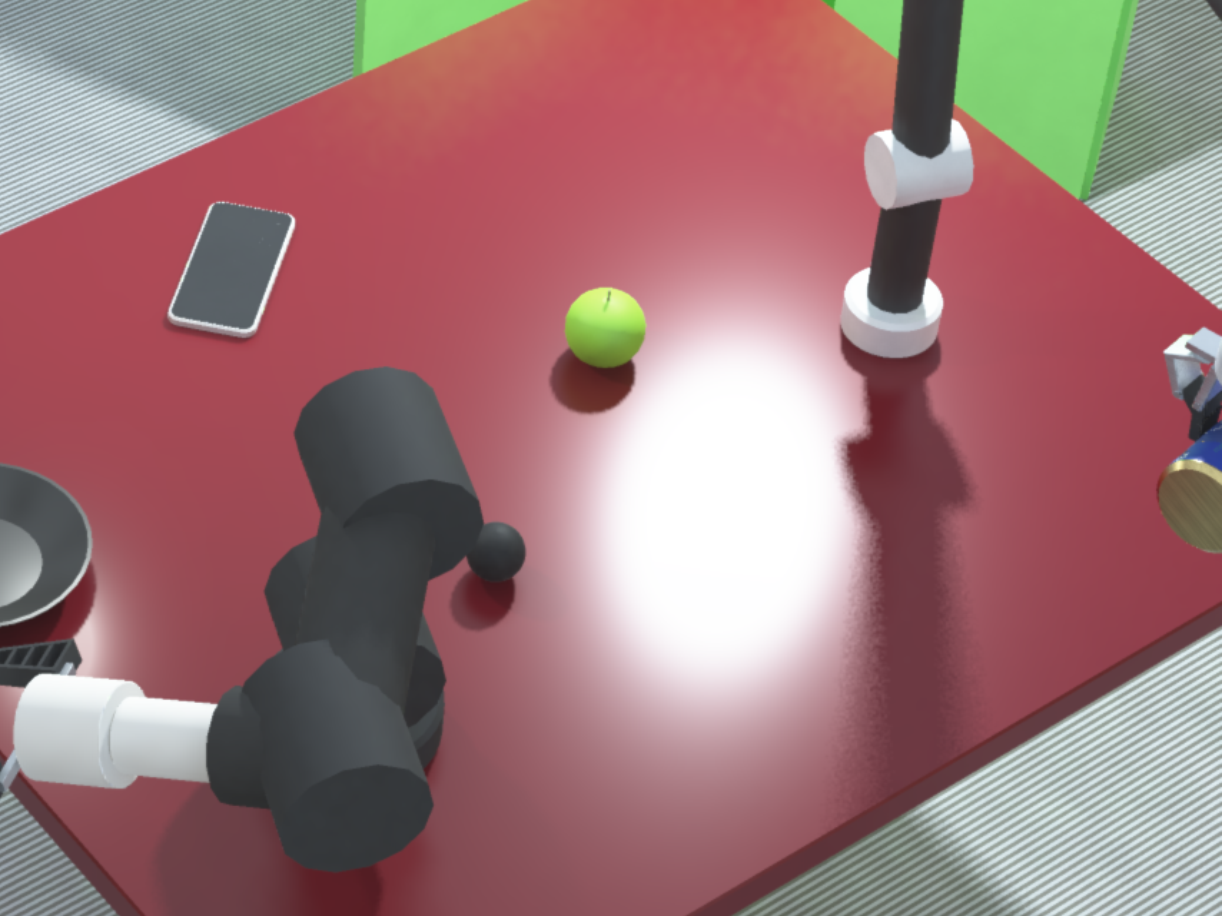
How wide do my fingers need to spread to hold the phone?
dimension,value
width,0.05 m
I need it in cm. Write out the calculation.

Real span = 5.0 cm (your figure)
Answer: 5.0 cm
